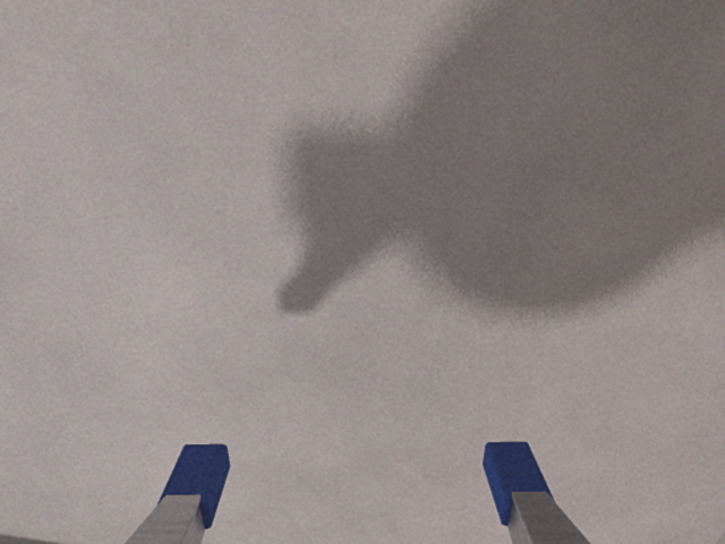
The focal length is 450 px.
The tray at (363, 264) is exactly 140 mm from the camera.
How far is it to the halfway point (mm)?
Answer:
70 millimetres
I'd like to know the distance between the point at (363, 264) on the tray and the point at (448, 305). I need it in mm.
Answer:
~31 millimetres
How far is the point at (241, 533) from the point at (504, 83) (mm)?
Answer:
~195 millimetres
